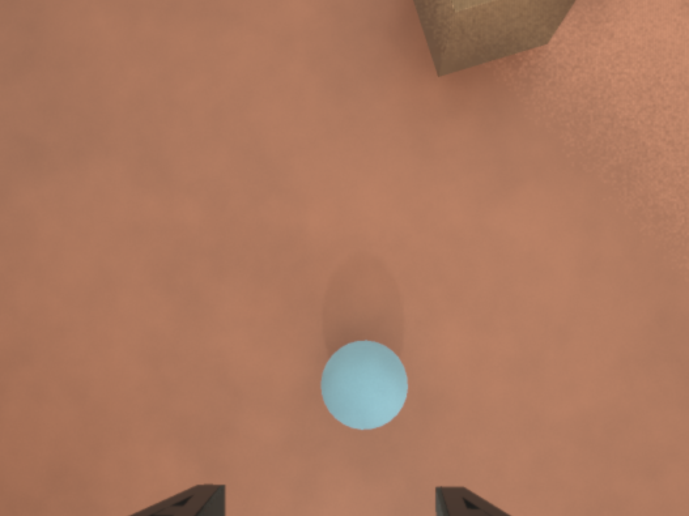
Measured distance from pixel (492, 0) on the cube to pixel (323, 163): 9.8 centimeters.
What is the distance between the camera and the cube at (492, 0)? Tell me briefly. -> Along the camera's viewing axis, the cube at (492, 0) is 18.4 centimeters out.
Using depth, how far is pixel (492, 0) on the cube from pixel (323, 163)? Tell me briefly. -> The direct distance between pixel (492, 0) on the cube and pixel (323, 163) works out to 9.8 centimeters.
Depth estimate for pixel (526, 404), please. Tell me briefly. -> The camera sees pixel (526, 404) at a depth of 22.2 centimeters.
